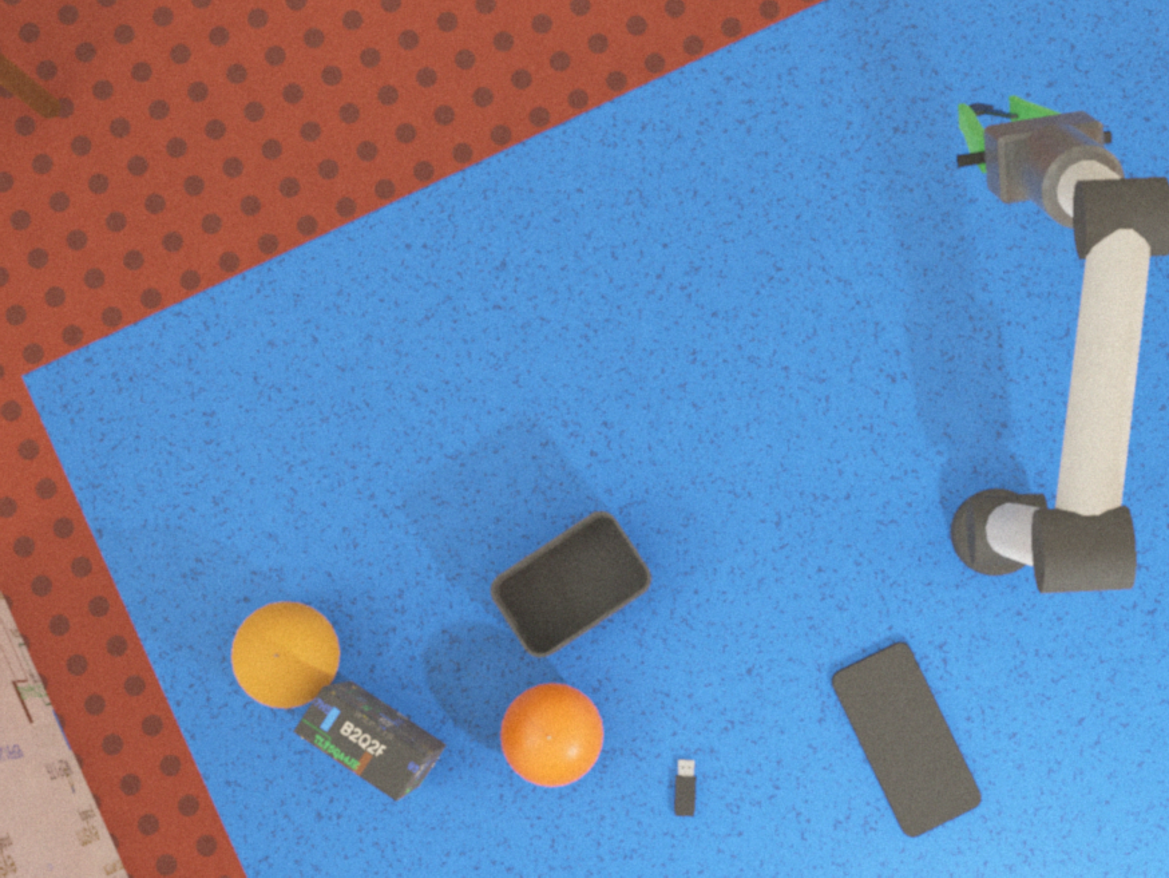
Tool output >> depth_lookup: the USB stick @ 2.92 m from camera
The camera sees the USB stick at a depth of 2.92 m.
